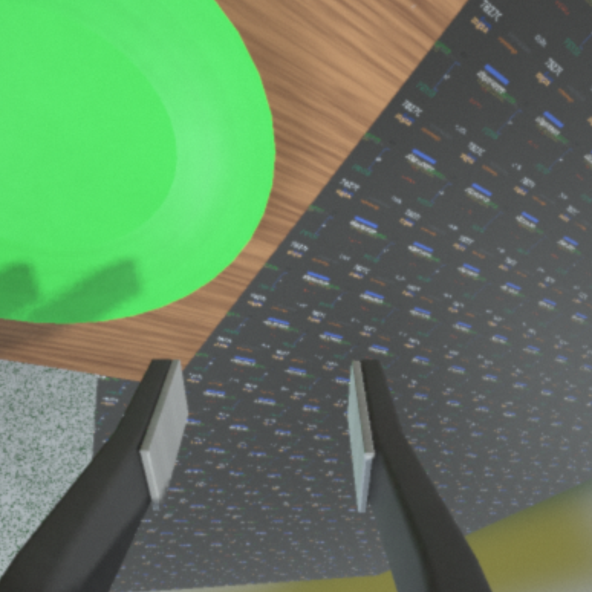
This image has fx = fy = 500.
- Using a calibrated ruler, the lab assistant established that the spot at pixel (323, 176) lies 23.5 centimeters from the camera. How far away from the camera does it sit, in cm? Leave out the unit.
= 23.5
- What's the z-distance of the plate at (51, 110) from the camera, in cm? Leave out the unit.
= 18.7
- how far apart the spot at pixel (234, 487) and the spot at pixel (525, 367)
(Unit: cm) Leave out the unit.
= 118.7
